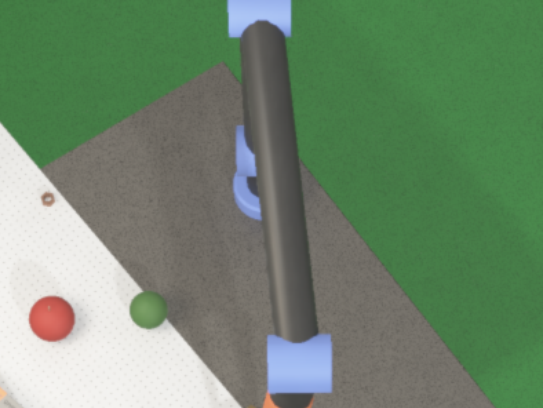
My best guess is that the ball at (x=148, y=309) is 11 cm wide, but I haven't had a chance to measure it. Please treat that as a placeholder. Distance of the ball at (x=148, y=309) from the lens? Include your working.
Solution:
Real size ≈ 5.4 cm
Edge pixels: (130, 310), (167, 310)
Apparent size = 167 - 130 = 37 px
Focal length ≈ 2090 px
Depth = focal length * real size / apparent size = 2090 * 5.4 / 37 = 305.0 cm
